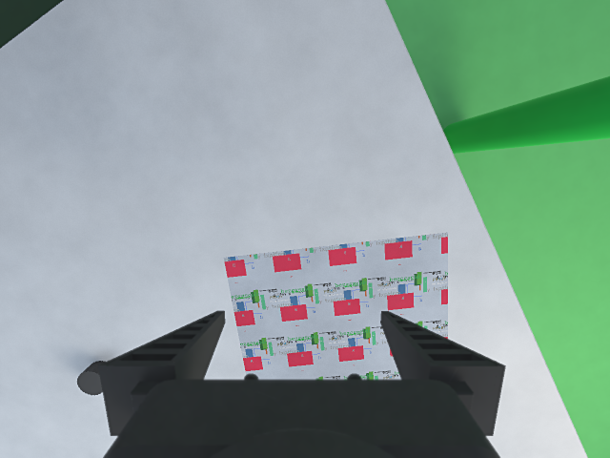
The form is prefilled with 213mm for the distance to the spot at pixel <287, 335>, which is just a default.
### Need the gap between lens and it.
270mm.

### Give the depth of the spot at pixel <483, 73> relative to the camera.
781mm.

